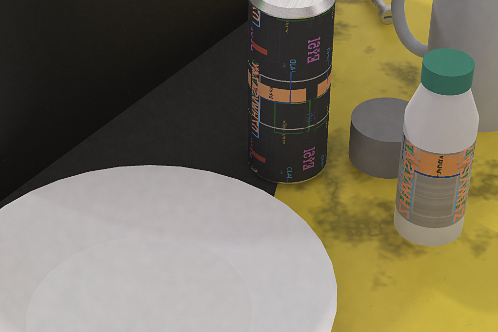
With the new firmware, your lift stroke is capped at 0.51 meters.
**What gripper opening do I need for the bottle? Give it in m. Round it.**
0.04

